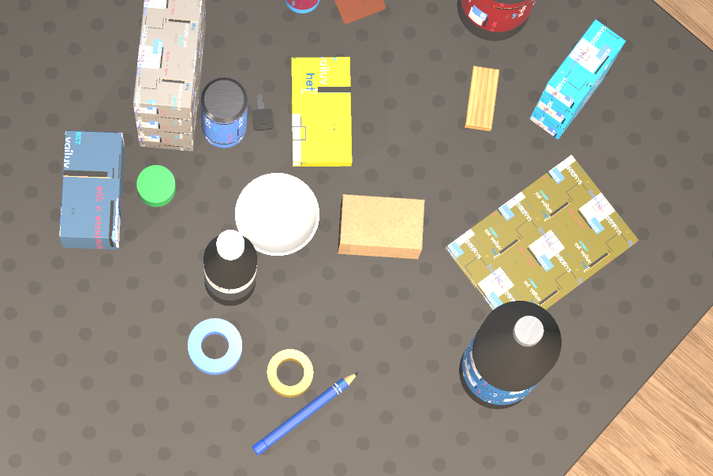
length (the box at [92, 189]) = 13 cm
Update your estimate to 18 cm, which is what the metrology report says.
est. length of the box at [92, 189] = 18 cm
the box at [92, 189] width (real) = 9 cm
